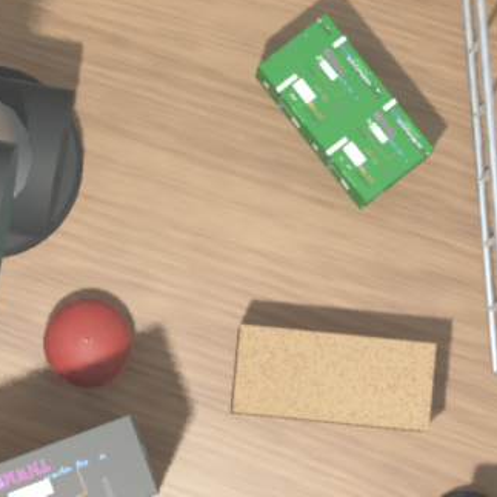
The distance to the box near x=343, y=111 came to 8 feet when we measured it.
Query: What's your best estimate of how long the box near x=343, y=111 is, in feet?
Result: 0.5
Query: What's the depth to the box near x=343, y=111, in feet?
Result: 8
